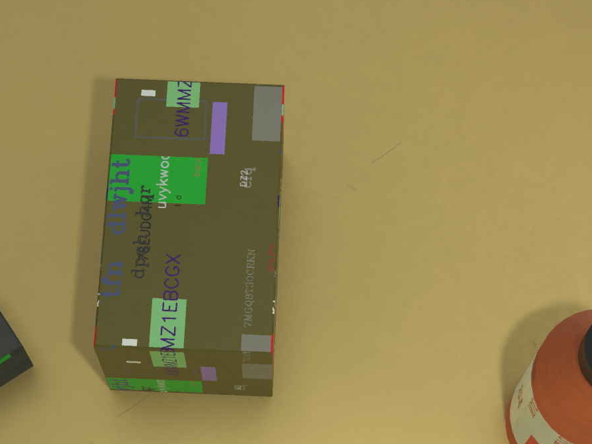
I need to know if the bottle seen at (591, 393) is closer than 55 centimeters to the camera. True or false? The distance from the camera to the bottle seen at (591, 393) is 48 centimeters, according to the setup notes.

True

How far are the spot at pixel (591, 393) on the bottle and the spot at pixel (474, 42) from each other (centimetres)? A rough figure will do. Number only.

18

